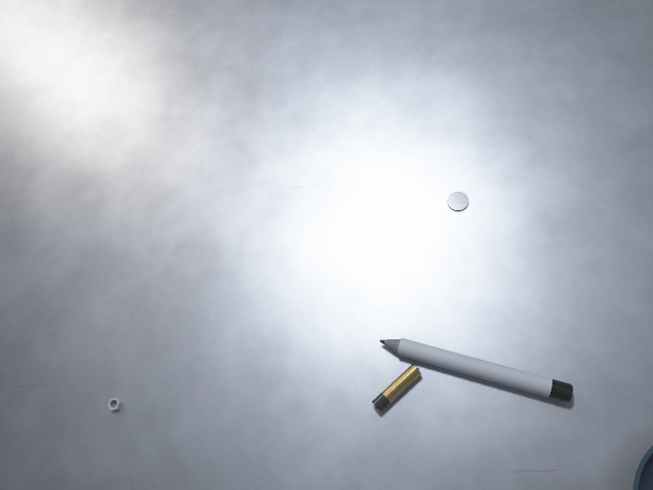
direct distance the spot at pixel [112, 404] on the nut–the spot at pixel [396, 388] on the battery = 10 inches
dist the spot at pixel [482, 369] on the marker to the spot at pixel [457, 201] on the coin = 6 inches
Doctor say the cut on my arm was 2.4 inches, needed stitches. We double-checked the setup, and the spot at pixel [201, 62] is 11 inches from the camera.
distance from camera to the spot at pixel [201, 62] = 11 inches
